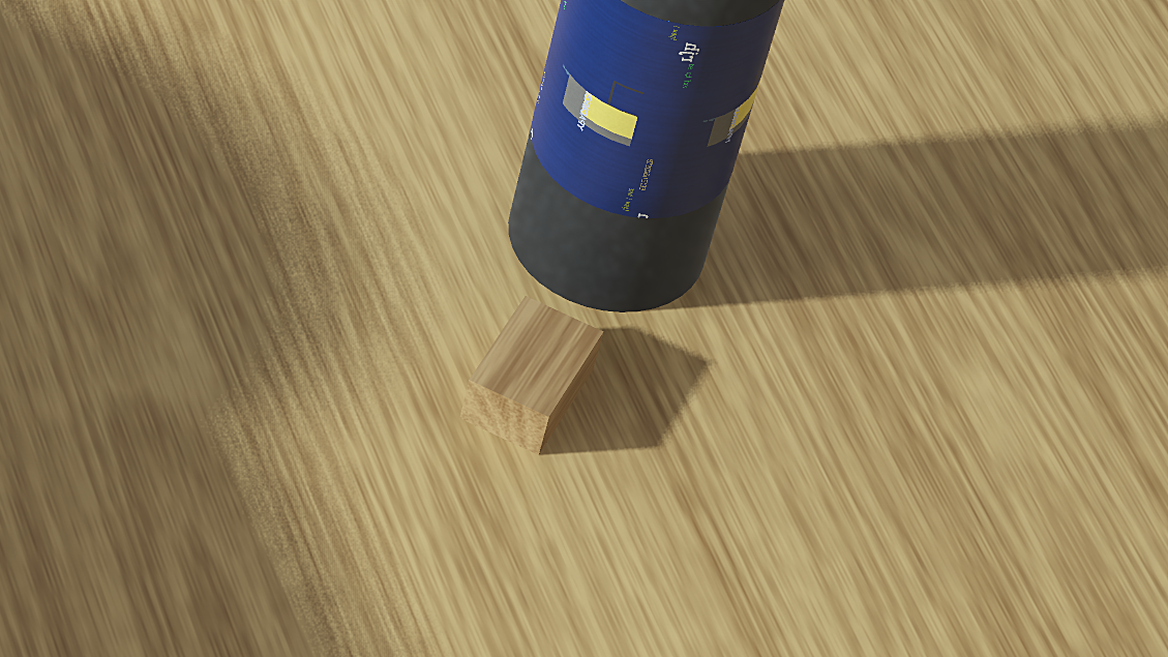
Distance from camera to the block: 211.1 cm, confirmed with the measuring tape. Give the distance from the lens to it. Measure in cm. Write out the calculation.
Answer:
Distance from the camera = 211.1 cm (your figure)
Answer: 211.1 cm
